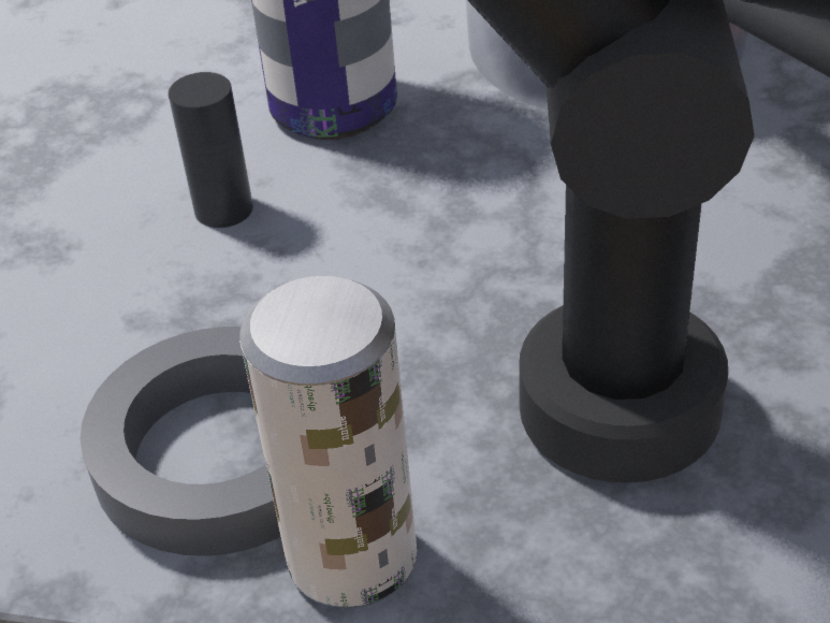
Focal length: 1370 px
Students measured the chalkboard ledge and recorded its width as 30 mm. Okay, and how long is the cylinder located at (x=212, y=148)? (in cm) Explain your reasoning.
Distance from the camera ≈ 69.7 cm
Edges: (196, 73), (227, 226)
Size in pixels = √((227 − 196)² + (226 − 73)²) = 156 px
Real size = distance from the camera × size in pixels ÷ focal length = 69.7 × 156 ÷ 1370 = 7.9 cm
